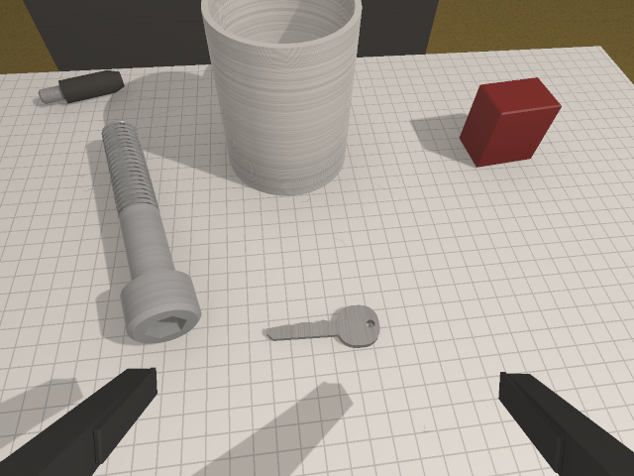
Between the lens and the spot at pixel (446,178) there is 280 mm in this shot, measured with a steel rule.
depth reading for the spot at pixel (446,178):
280 mm.
